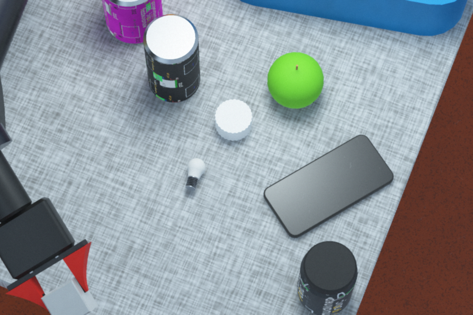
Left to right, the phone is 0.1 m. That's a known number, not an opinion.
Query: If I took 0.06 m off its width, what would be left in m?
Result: 0.04
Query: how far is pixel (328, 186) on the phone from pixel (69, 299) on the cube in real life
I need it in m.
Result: 0.5
